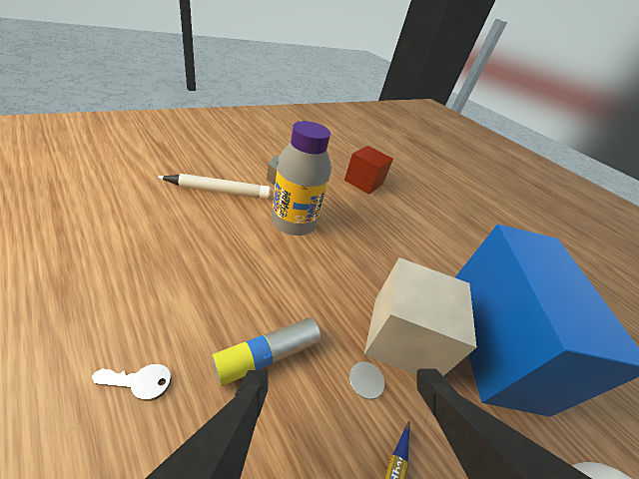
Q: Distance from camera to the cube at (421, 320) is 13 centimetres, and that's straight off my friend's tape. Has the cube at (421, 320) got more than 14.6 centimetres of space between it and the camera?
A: No
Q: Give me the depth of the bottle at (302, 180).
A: 17.9 centimetres
